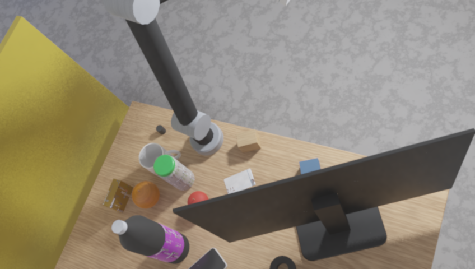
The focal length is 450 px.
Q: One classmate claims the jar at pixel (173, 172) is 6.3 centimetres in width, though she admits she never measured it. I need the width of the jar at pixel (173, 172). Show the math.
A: Depth ≈ 124.7 cm
Opposite edges: (168, 181), (180, 163)
Size in pixels = √((180 − 168)² + (181 − 163)²) = 22 px
True size = depth × size in pixels / focal length = 124.7 × 22 / 450 = 6.1 cm
